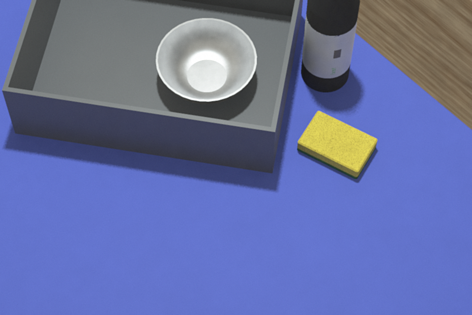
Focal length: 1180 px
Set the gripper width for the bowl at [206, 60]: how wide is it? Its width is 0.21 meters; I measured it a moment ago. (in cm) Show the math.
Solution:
Physical span = 21.0 cm (from the question)
No estimate is needed, so the answer is 21.0 cm.
